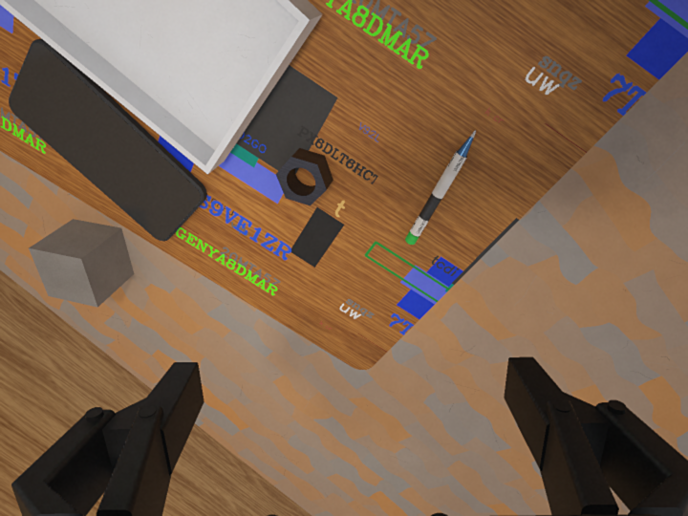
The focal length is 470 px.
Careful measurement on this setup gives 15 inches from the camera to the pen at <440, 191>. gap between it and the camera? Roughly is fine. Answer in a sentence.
The z-distance from the camera to the pen at <440, 191> is 15 inches.
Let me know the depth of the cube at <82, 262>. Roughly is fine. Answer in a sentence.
The cube at <82, 262> has a depth from the camera of 18 inches.
